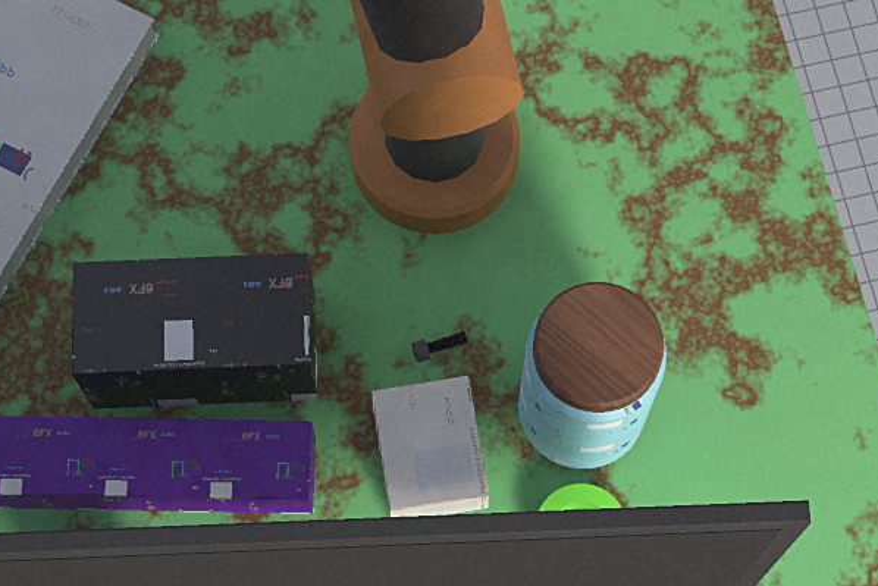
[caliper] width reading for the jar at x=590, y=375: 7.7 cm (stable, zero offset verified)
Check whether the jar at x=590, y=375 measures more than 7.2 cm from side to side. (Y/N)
Y
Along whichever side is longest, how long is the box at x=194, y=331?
roughly 14.5 cm
